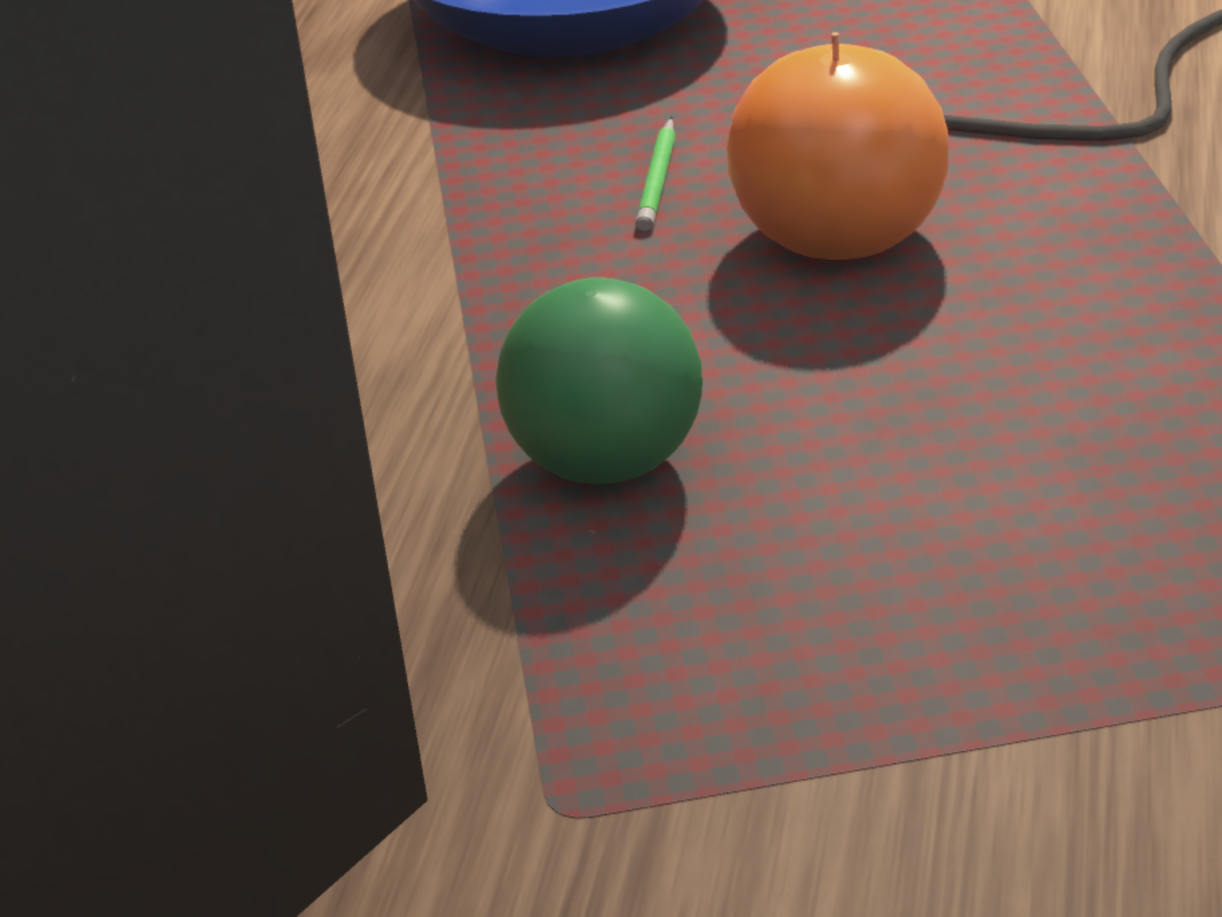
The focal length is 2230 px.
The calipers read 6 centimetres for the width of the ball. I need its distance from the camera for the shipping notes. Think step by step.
True size = 6.0 cm (from the question)
Edges: (507, 335), (690, 426)
Apparent size = √((690 − 507)² + (426 − 335)²) = 204 px
Distance = focal length × true size ÷ apparent size = 2230 × 6.0 ÷ 204 = 65.6 cm
